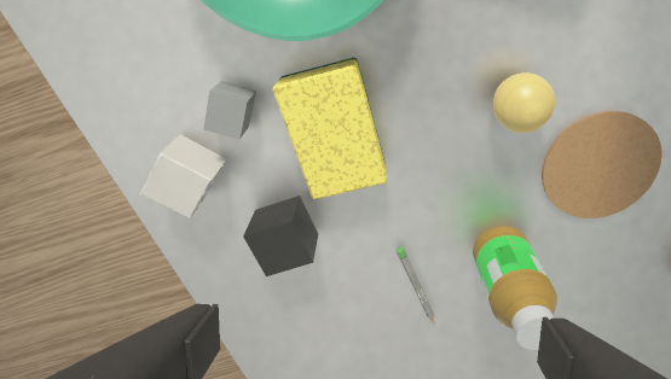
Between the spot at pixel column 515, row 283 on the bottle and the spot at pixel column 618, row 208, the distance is 5 in.
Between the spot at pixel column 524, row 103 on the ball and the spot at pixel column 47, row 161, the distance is 47.9 in.
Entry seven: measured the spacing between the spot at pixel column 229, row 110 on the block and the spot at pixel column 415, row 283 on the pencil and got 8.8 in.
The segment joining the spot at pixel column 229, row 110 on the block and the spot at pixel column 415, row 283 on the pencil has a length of 8.8 in.
